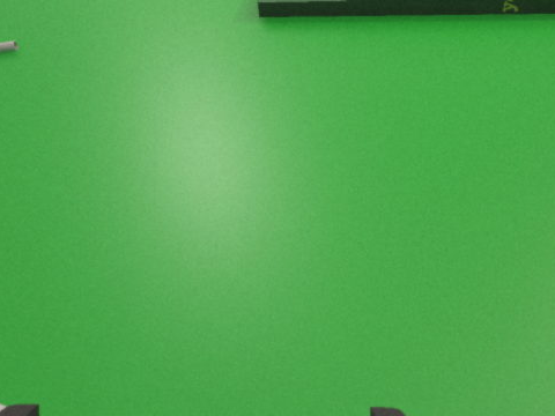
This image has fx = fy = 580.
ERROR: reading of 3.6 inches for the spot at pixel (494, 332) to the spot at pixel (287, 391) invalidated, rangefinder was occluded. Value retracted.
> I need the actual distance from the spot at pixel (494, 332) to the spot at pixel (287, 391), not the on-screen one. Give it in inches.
Estimated: 2.6 inches.
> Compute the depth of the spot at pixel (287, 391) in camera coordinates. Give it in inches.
It's about 6.7 inches away.
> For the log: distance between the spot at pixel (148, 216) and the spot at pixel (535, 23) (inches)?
Around 9.2 inches, point to point.
